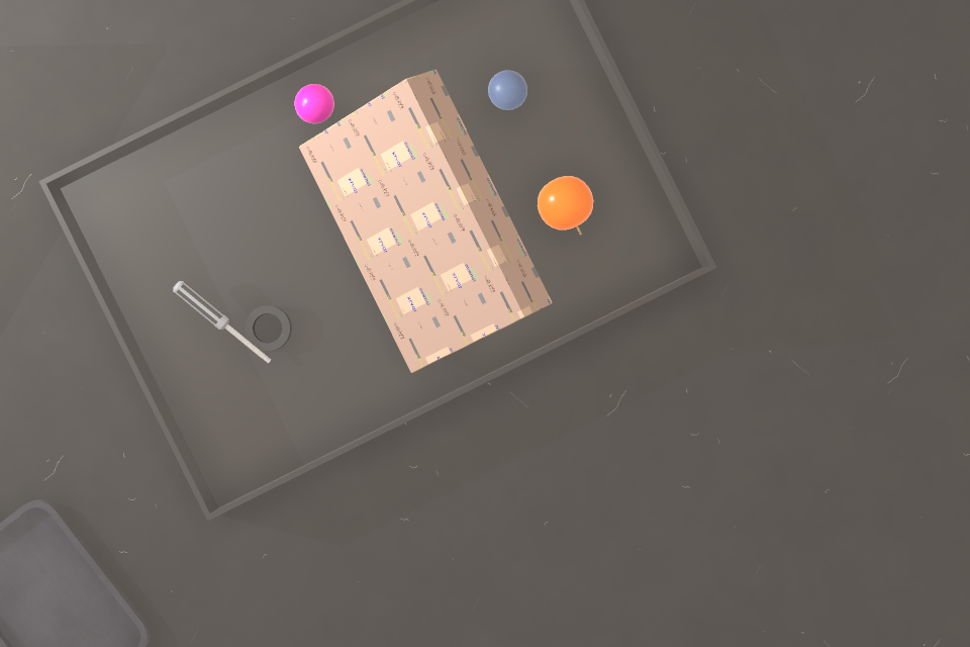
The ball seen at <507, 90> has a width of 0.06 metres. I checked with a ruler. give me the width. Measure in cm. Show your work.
Real size ~ 6.0 cm (from the question)
So the width is 6.0 cm.
